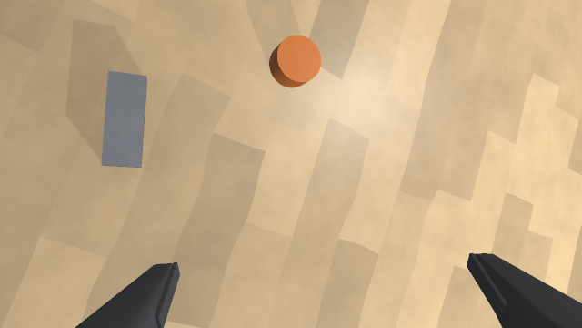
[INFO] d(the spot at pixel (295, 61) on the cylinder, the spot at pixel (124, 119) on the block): 155 mm
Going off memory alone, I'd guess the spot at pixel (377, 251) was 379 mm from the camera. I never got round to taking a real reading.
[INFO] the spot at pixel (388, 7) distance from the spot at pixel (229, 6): 177 mm
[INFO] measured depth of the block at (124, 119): 292 mm
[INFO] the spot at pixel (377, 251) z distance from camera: 393 mm
